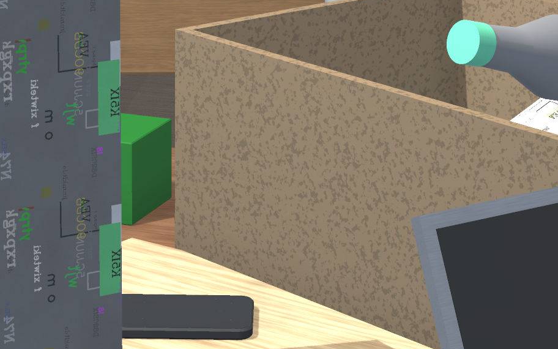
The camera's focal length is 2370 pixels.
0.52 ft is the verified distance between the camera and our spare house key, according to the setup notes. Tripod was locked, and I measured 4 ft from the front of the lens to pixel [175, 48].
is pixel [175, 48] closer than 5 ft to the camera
yes
